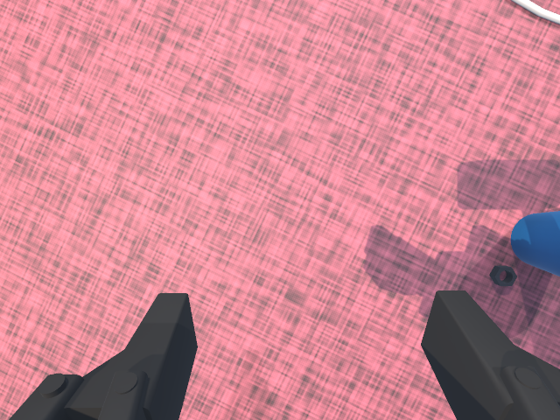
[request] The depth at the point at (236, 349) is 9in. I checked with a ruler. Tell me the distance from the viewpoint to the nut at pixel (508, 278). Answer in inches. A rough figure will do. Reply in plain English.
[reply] Along the camera's viewing axis, the nut at pixel (508, 278) is 8in out.
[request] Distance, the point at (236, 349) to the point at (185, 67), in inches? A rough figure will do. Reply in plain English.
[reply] Straight-line distance, the point at (236, 349) to the point at (185, 67): 8in.
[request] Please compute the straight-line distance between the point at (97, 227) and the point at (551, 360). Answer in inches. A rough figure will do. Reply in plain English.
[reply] The distance from the point at (97, 227) to the point at (551, 360) is 13in.
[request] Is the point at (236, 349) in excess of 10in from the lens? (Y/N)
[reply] N
